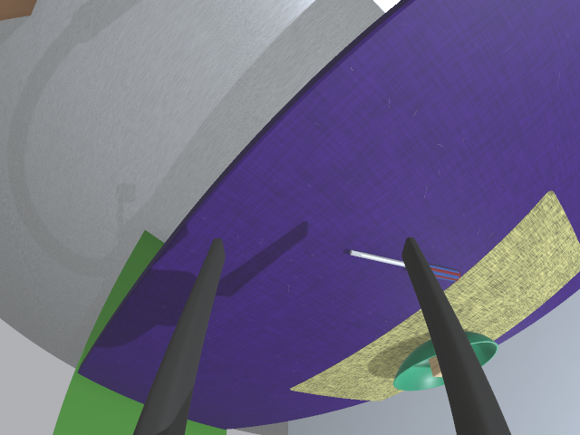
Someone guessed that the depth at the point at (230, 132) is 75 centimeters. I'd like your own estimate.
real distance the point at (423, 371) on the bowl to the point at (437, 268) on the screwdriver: 28.1 centimeters.
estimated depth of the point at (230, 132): 91.7 centimeters.
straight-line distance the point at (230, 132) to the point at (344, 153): 79.4 centimeters.
